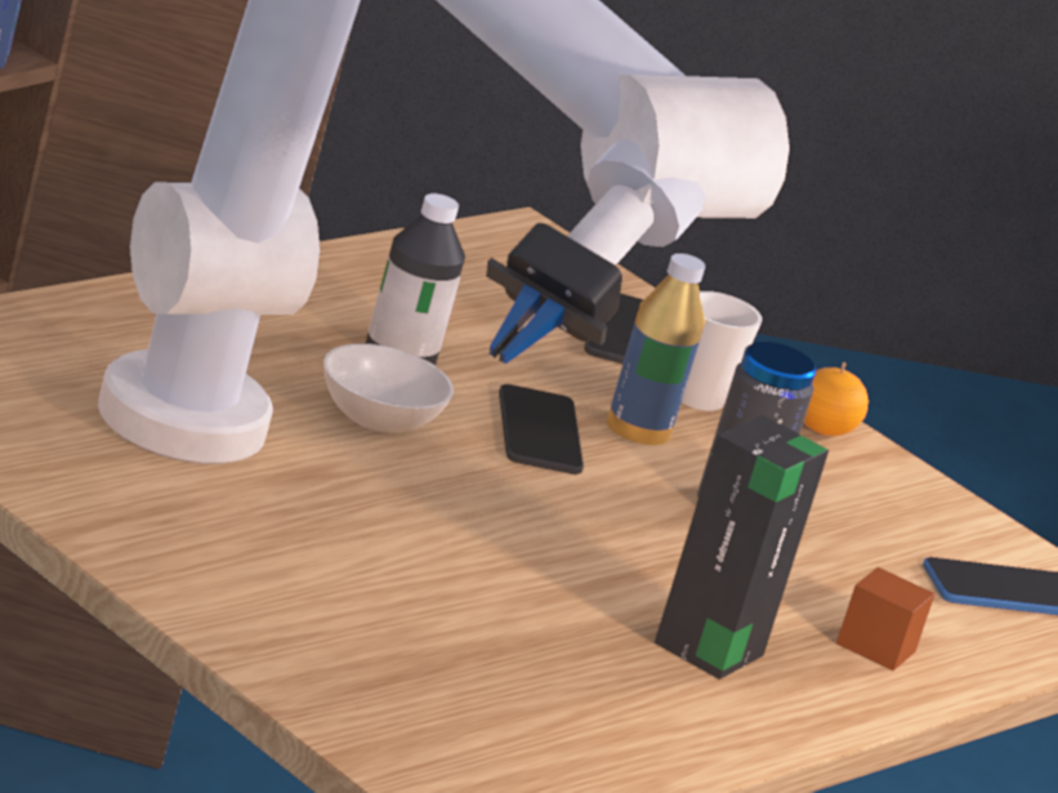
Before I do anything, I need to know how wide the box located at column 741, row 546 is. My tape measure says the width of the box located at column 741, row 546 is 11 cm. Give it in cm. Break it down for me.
Actual size ≈ 11.0 cm (from the question)
No estimate is needed, so the answer is 11.0 cm.
